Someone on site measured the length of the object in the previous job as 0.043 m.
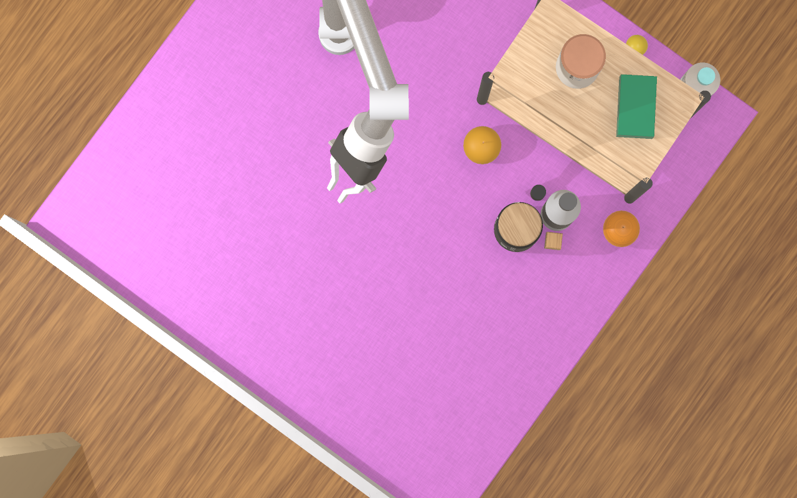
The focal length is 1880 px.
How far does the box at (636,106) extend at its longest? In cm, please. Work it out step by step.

Distance ≈ 315.9 cm
Opposite edges: (635, 138), (638, 75)
Apparent span = √((638 − 635)² + (138 − 75)²) = 63 px
True span = distance × apparent span / focal length = 315.9 × 63 / 1880 = 10.6 cm
